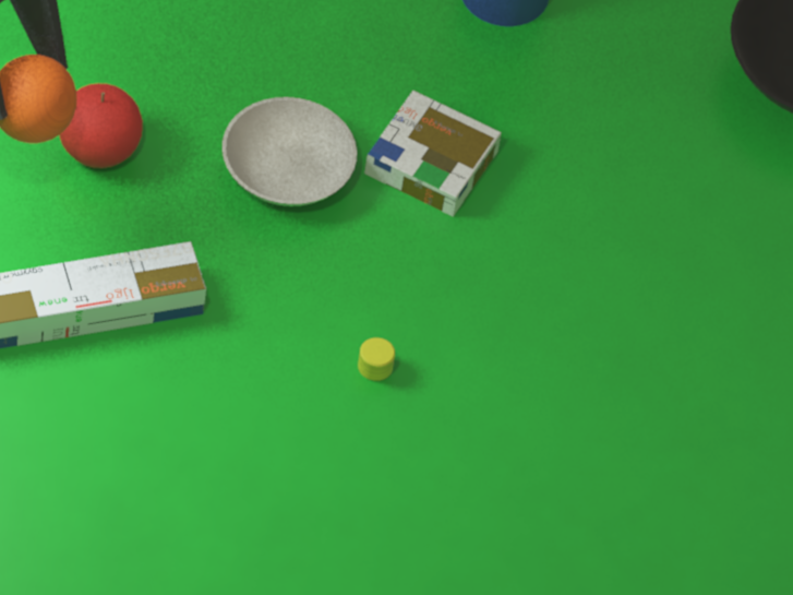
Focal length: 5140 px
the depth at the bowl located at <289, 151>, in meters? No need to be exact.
Roughly 4.2 m.

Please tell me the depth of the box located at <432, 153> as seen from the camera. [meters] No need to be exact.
Roughly 4.2 m.

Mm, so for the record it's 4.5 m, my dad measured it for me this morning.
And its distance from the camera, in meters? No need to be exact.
4.5 m.

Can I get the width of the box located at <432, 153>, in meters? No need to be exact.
Roughly 0.1 m.

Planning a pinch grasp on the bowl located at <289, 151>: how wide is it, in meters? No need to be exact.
Roughly 0.1 m.

